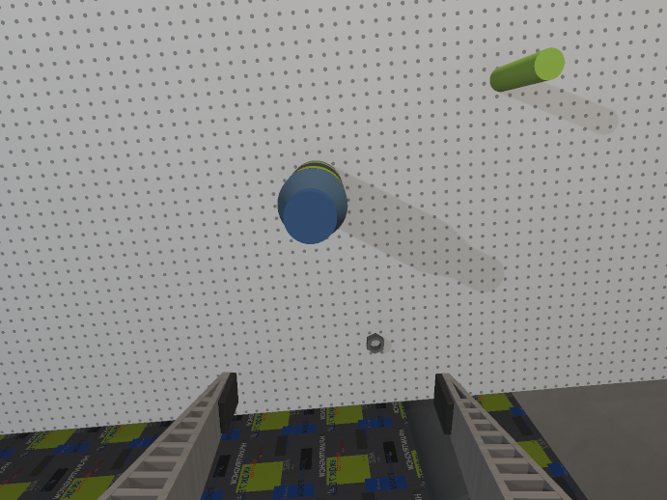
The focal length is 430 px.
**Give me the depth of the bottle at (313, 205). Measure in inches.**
9.3 in

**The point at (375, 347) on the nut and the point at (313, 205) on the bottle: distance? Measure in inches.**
8.8 in

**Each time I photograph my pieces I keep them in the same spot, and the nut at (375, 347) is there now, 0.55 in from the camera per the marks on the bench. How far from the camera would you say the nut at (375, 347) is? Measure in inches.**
Roughly 16.3 in. The 0.55 in figure must have the wrong number or unit.

